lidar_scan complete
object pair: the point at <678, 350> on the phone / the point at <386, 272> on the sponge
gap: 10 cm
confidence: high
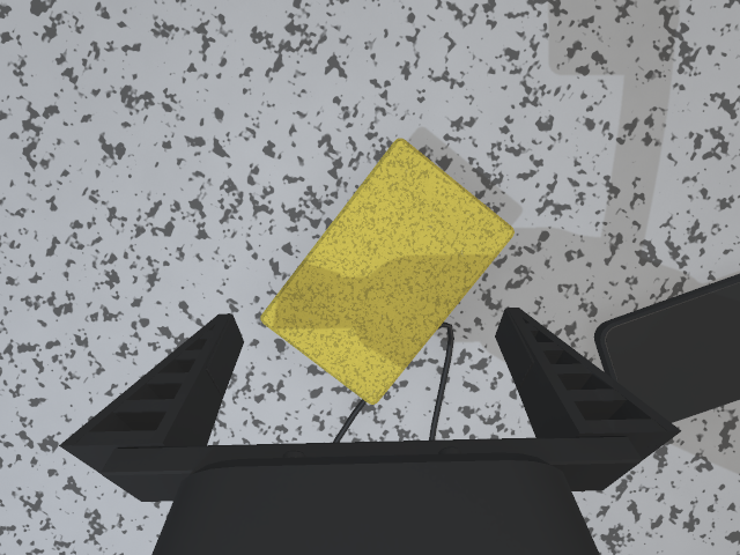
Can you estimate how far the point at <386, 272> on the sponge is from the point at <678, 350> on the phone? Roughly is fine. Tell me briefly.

That's given as 10 cm.

